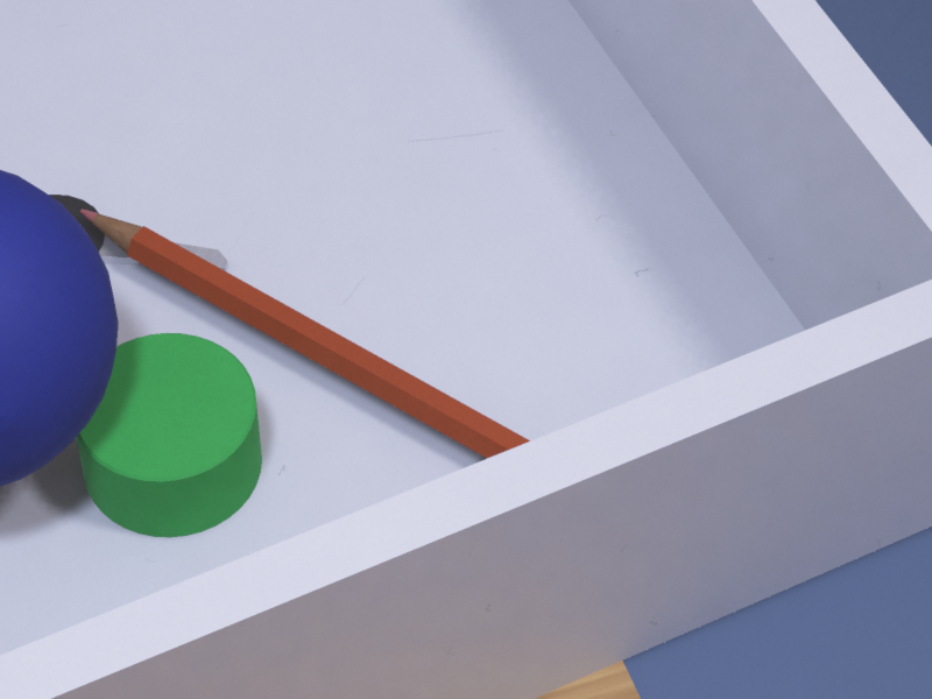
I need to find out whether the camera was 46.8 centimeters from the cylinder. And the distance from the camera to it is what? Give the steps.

Real size: about 3.8 cm
Edge pixels: (78, 444), (257, 426)
Size in the image = sqrt((257 - 78)^2 + (444 - 426)^2) = 180 px
Focal length: about 2630 px
Distance from the camera = focal length * real size / size in the image = 2630 * 3.8 / 180 = 55.5 cm
